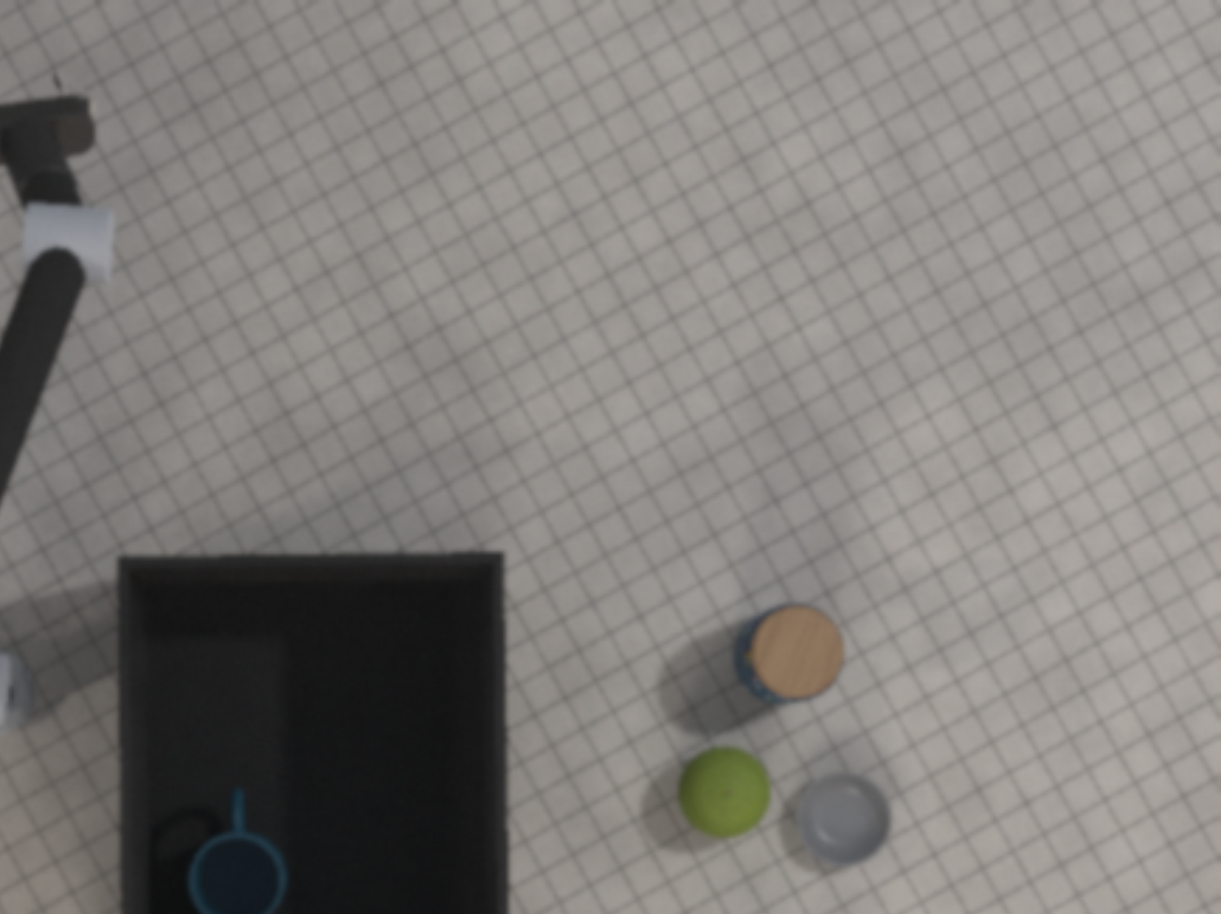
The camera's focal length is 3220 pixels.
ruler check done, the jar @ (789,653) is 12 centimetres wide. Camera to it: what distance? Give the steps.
Physical size = 12.0 cm, as given
Edge pixels: (734, 667), (841, 640)
Apparent size = √((841 − 734)² + (667 − 640)²) = 110 px
Depth = focal length × physical size / apparent size = 3220 × 12.0 / 110 = 351.3 cm
